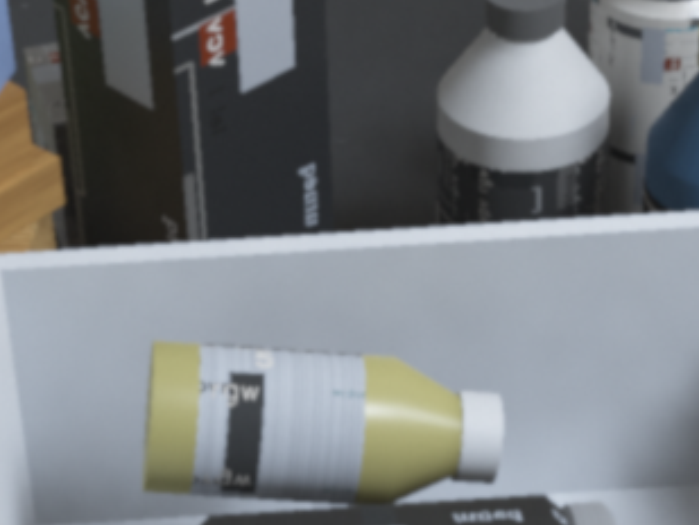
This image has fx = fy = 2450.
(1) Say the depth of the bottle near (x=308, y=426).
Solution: 77.7cm.
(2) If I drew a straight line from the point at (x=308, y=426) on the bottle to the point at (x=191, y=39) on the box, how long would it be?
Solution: Estimated: 17.3cm.
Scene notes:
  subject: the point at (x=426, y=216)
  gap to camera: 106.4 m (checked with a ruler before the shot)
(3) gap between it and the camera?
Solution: 106.4 m can't be right. It looks like about 106.4cm.
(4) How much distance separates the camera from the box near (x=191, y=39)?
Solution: About 88.1cm from the camera.
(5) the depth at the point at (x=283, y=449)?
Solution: Around 77.7cm.
